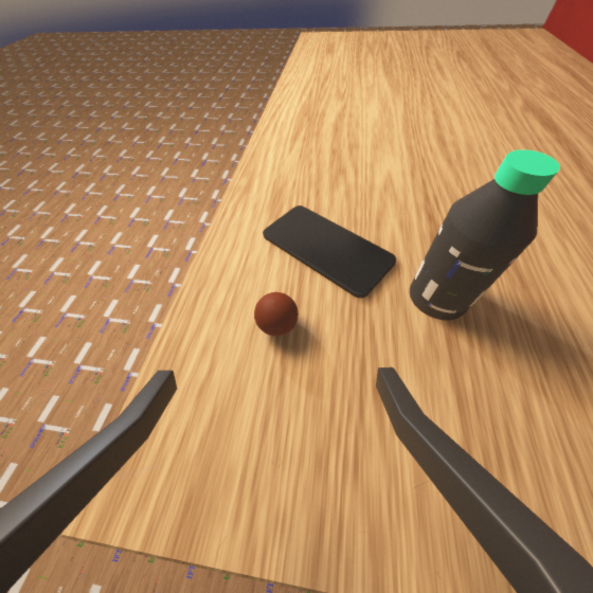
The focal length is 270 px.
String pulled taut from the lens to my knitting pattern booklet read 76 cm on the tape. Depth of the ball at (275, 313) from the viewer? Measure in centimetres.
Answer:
About 24 cm
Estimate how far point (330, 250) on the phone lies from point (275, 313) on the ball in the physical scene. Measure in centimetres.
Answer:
About 12.6 cm
